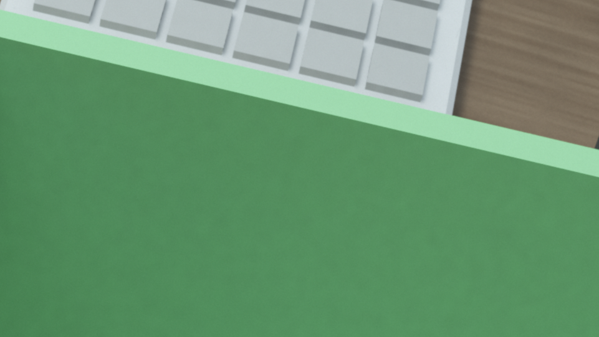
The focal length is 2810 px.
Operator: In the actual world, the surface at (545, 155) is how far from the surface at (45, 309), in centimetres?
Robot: 10.7
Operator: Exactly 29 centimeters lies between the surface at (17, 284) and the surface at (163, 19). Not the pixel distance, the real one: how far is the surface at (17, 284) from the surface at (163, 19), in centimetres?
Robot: 29
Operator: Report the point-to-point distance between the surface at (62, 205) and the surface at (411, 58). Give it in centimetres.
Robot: 31.7
